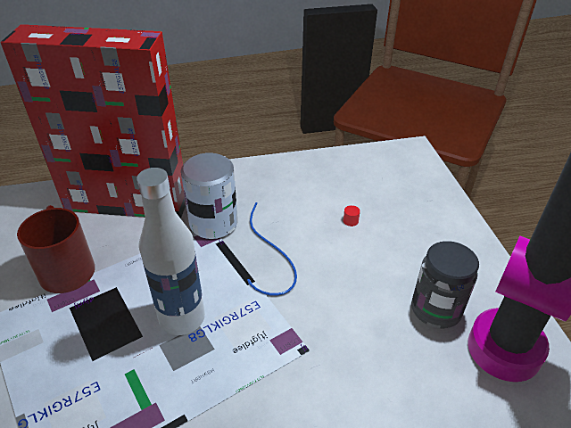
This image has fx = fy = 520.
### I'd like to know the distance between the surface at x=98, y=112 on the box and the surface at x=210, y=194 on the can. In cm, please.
18.2 centimeters

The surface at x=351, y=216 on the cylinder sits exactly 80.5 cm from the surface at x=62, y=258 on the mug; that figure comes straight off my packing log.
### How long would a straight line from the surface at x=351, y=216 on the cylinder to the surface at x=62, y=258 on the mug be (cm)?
80.5 centimeters

